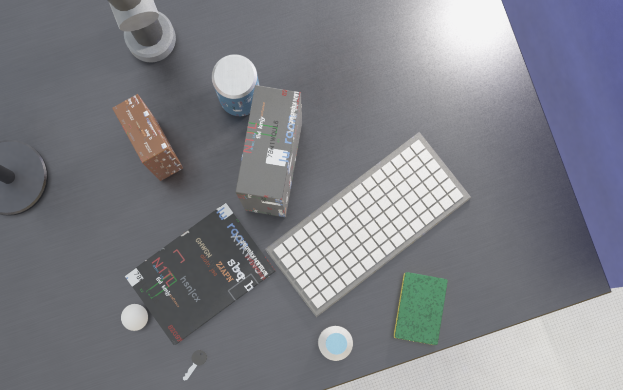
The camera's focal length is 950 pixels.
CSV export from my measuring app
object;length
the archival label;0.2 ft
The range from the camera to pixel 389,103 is 4.9 ft.
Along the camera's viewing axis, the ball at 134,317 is 4.6 ft out.
